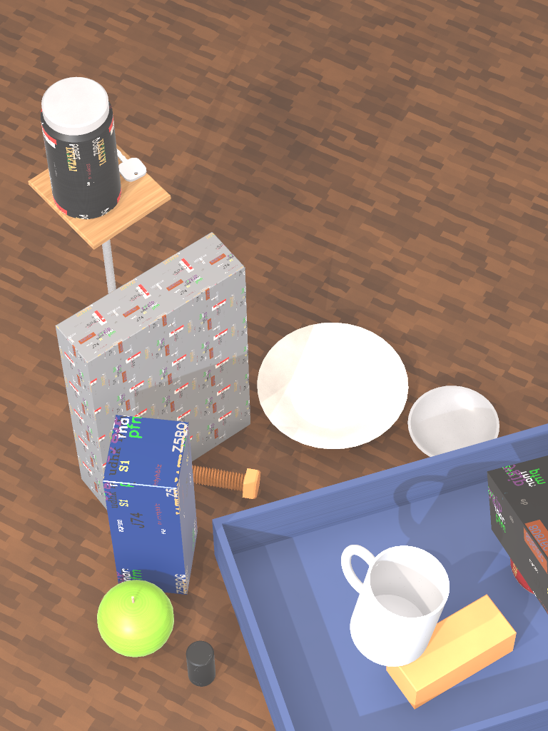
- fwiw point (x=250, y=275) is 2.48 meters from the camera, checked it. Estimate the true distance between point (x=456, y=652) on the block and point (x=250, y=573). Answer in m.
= 0.25
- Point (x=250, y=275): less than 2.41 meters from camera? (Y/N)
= N
